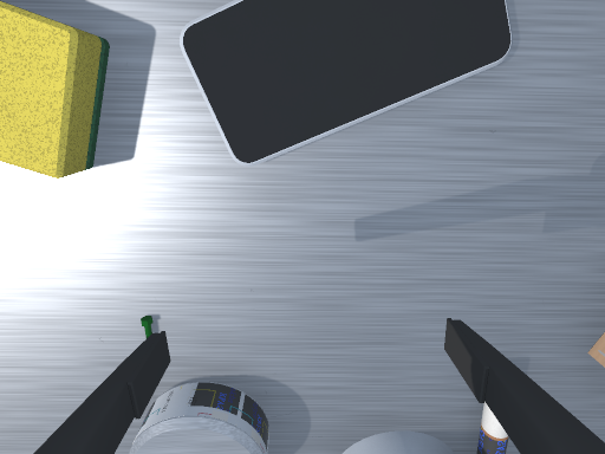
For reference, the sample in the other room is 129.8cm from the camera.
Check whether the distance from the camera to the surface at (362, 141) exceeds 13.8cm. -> yep
